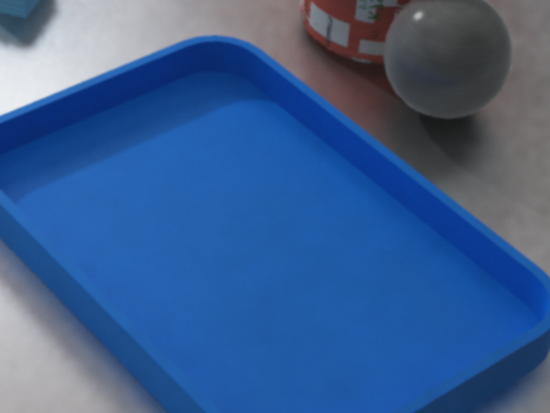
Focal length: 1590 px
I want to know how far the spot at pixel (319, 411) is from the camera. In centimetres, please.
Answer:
67.8
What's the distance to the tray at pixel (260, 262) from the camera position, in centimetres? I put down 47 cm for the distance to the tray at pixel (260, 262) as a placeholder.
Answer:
74.5
